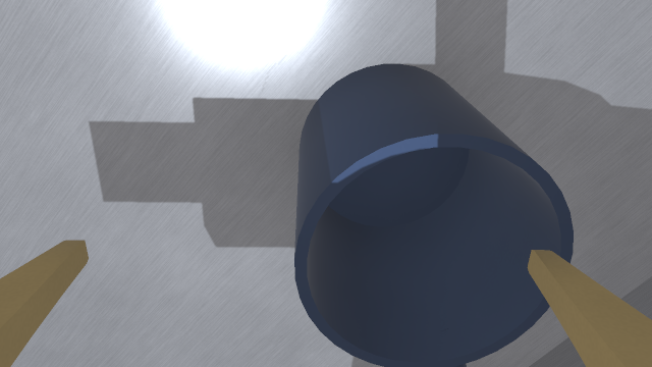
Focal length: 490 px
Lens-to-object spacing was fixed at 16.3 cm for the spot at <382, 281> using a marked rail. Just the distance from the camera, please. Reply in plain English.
That's 16.3 cm.

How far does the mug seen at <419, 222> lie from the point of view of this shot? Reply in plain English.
19.5 cm from the camera.

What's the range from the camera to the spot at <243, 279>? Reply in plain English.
21.1 cm.

